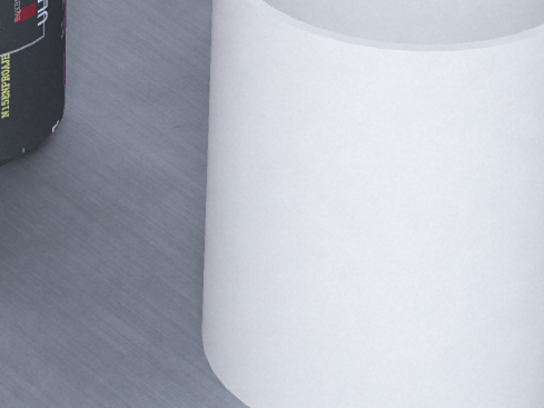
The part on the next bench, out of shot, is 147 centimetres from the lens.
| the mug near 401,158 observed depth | 89 centimetres |
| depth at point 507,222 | 91 centimetres |
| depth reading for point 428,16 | 97 centimetres |
